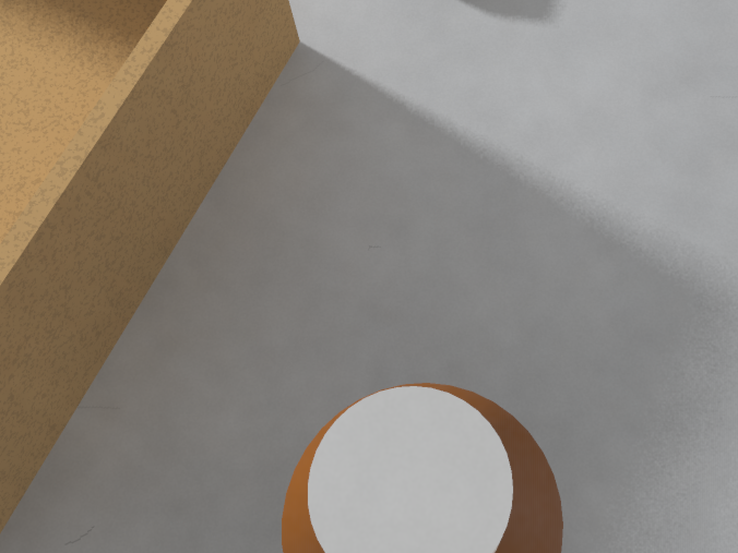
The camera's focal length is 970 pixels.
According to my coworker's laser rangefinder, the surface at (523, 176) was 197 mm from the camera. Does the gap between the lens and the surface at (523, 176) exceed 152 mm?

yep

